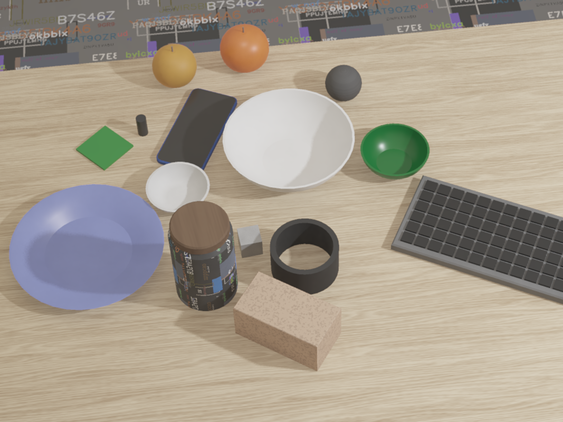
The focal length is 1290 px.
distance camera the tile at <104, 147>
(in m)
1.87
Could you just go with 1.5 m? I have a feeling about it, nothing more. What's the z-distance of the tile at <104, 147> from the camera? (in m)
1.87
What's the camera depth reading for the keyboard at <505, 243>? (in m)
1.73
